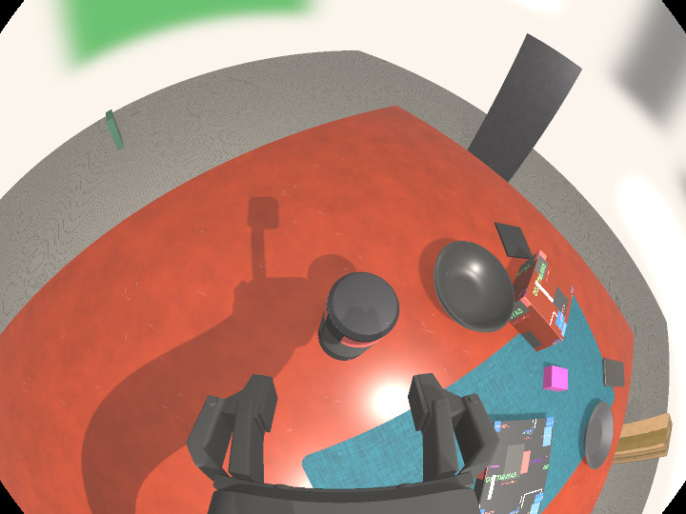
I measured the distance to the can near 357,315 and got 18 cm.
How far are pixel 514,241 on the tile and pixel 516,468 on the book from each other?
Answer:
38 cm.
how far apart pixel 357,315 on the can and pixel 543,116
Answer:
181.9 cm.
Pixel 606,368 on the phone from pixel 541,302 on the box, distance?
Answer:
30.8 cm.
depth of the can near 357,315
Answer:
18 cm.
